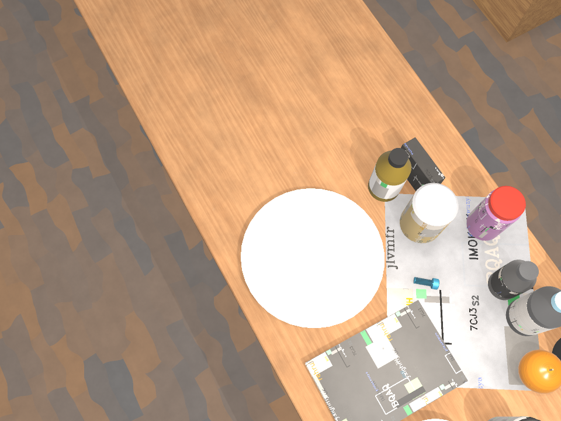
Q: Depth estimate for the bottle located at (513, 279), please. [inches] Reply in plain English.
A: It's roughly 37.8 in from the lens.
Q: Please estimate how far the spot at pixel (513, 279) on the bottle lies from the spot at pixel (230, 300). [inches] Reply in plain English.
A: The distance is about 37.9 in.
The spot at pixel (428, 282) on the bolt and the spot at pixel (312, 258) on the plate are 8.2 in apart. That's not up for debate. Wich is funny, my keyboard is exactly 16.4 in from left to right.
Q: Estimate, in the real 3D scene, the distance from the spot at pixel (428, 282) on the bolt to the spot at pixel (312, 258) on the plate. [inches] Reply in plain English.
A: 8.2 in, as you mentioned.
